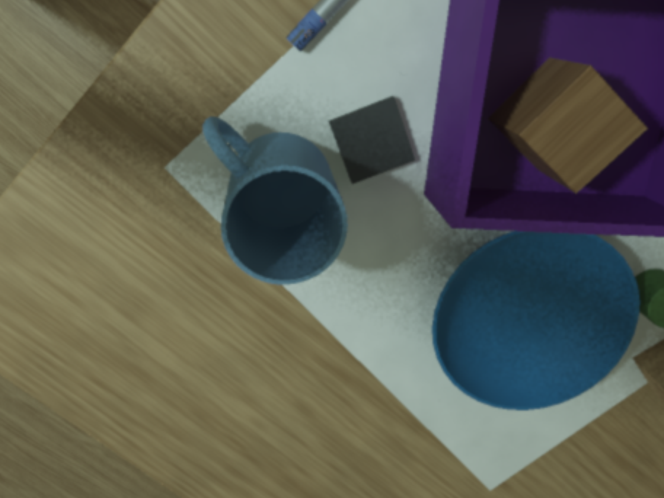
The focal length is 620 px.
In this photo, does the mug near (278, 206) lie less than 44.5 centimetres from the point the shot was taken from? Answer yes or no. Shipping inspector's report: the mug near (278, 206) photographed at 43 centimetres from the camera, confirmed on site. yes
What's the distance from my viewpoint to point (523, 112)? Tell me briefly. That's 38.6 centimetres.
